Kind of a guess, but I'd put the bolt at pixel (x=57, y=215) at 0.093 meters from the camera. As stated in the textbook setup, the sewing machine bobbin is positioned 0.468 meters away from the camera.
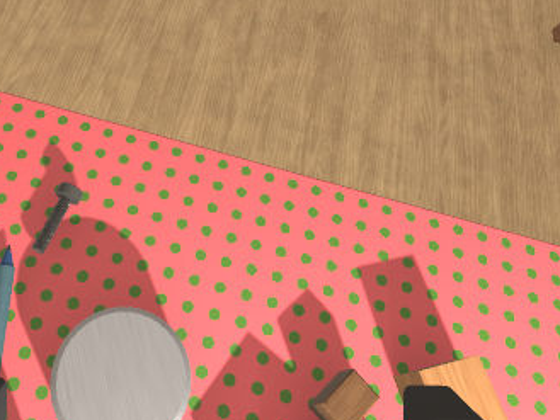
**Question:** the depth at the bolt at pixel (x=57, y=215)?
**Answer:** 0.37 meters

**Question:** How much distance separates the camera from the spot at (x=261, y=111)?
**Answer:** 1.253 meters

